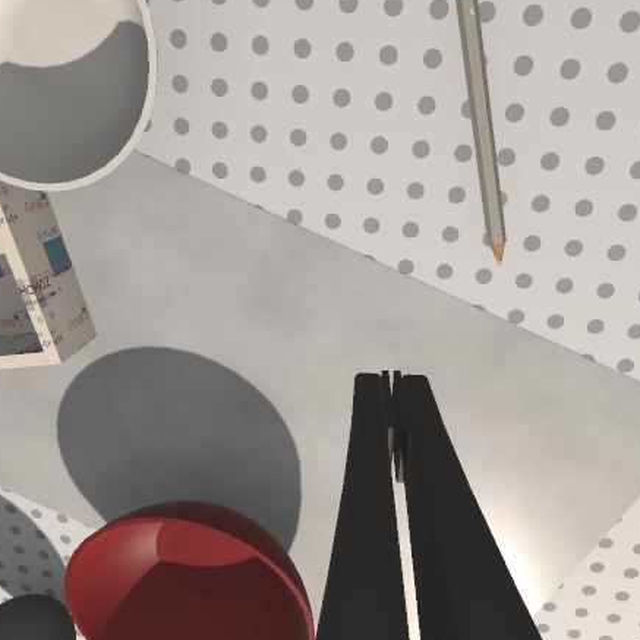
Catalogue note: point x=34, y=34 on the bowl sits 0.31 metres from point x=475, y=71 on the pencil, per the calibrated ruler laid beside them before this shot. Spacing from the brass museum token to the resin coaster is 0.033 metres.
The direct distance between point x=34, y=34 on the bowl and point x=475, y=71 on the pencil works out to 0.31 metres.
